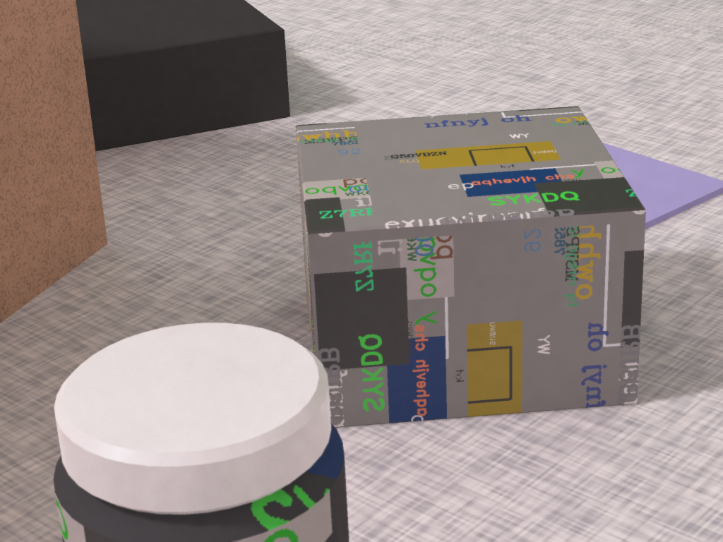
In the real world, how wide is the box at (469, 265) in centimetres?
~11.1 cm
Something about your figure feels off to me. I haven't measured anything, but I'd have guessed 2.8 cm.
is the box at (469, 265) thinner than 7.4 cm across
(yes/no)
no
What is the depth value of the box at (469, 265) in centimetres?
~47.3 cm
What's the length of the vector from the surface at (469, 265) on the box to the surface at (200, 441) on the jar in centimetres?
~19.5 cm
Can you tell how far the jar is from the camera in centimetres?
~29.4 cm
